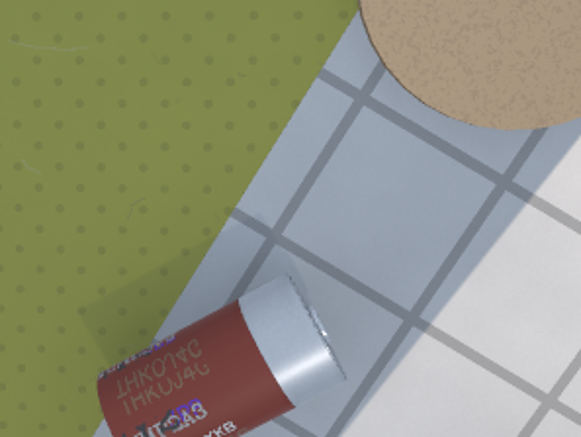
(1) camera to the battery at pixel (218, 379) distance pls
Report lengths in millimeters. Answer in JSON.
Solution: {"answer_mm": 218}
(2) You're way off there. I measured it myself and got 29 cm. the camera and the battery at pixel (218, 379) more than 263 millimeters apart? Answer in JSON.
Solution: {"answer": true}
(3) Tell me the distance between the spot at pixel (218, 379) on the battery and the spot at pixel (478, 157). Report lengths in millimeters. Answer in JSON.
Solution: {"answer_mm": 128}
